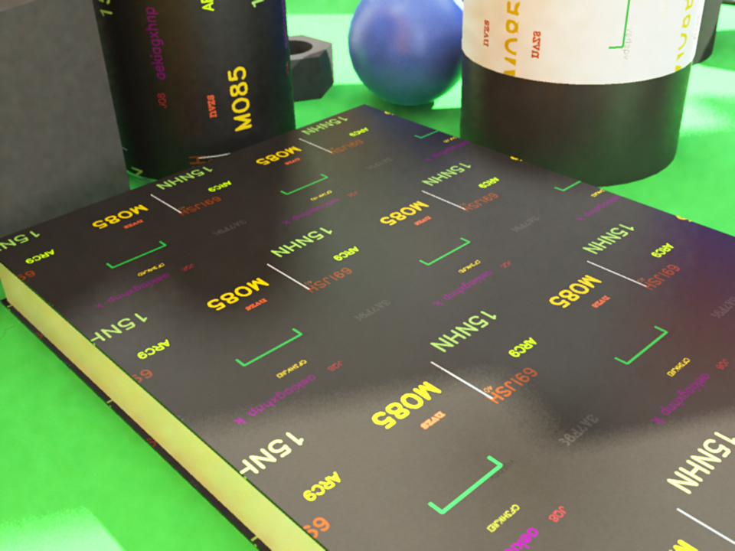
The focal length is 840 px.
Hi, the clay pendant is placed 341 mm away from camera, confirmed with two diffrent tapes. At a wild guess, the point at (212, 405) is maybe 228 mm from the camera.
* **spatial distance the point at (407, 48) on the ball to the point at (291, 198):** 118 mm
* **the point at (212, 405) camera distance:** 183 mm
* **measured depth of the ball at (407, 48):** 351 mm
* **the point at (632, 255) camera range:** 230 mm
